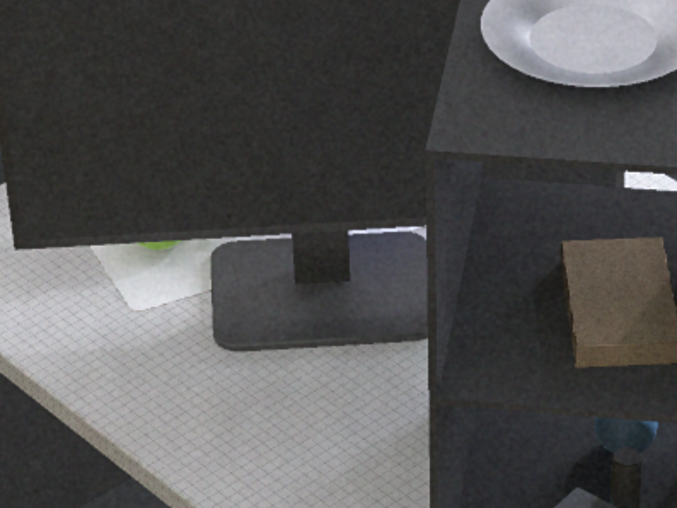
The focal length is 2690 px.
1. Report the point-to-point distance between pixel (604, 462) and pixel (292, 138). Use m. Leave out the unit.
0.43
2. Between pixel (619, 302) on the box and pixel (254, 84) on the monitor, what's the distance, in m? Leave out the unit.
0.47
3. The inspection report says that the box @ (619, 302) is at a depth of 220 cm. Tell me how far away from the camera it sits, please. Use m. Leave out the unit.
2.2
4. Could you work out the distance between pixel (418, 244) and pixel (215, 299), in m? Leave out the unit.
0.22
